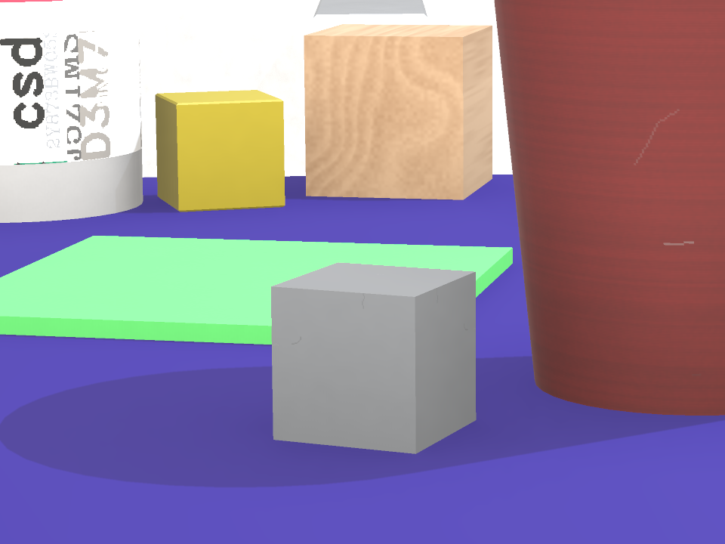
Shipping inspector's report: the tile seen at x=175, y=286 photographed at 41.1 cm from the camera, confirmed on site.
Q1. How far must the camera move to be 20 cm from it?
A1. 21.1 cm.

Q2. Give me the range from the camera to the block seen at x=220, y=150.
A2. About 51.6 cm.

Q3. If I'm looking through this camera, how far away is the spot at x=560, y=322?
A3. About 33.4 cm.

